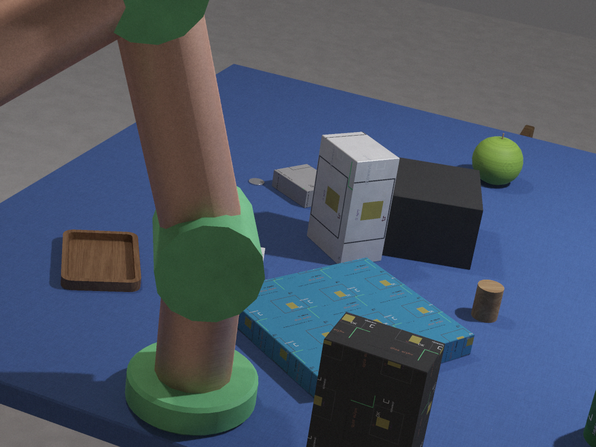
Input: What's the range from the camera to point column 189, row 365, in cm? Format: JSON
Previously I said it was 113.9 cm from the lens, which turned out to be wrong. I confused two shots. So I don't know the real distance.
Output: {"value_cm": 115.5}
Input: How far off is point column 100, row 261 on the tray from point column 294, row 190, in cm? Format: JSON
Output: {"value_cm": 36.8}
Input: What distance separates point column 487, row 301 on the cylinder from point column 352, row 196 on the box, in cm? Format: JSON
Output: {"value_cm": 22.4}
